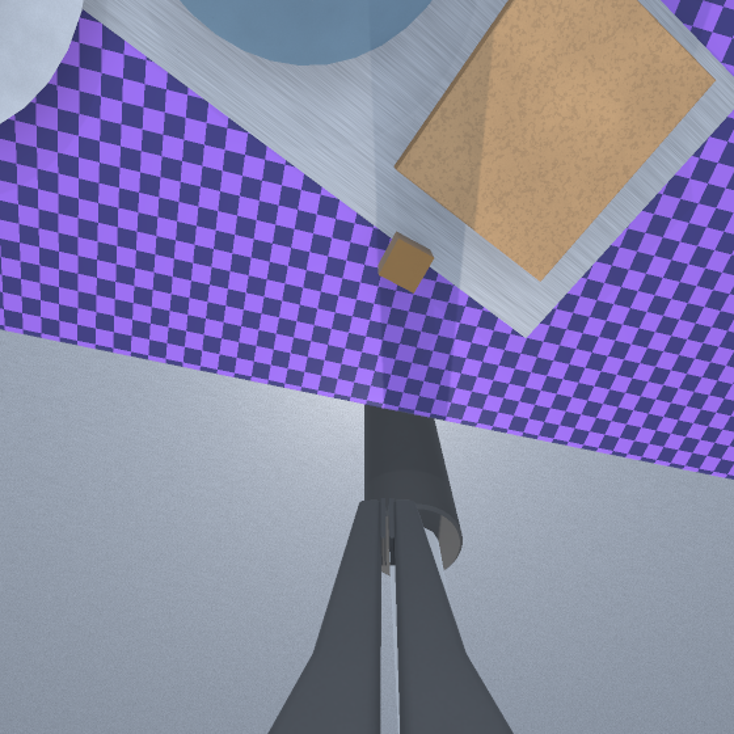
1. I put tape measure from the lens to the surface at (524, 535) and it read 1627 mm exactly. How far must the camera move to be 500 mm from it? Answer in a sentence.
It works out to 1127 mm.
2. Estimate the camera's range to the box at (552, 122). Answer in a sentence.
Seen from the camera, the box at (552, 122) lies at a depth of 317 mm.
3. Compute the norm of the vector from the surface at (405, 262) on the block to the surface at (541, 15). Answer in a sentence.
The vector from the surface at (405, 262) on the block to the surface at (541, 15) has a length of 159 mm.
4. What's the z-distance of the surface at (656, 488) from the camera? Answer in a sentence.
Measured from the camera, the surface at (656, 488) is 1554 mm away.
